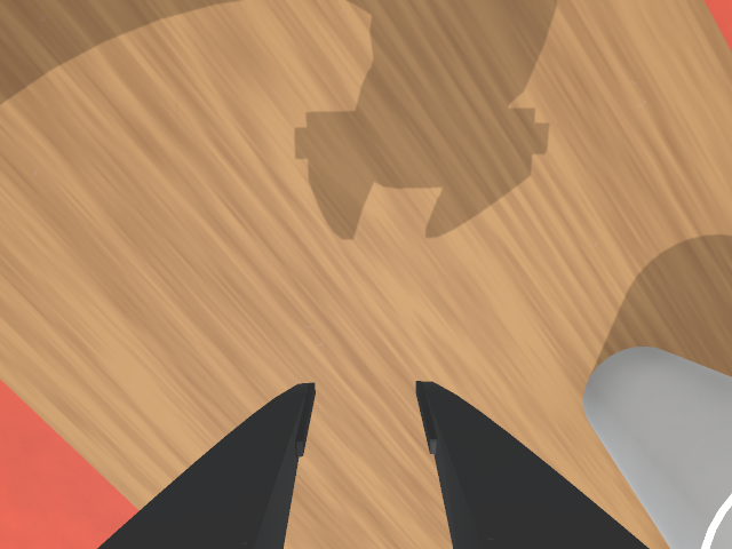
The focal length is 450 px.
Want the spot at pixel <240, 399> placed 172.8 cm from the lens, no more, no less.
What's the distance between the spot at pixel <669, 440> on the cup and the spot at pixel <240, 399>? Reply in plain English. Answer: Straight-line distance, the spot at pixel <669, 440> on the cup to the spot at pixel <240, 399>: 21.6 cm.
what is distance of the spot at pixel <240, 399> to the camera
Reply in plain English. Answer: Along the camera's viewing axis, the spot at pixel <240, 399> is 26.6 cm out.
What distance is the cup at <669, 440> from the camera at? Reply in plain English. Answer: The camera is separated from the cup at <669, 440> by 19 cm.
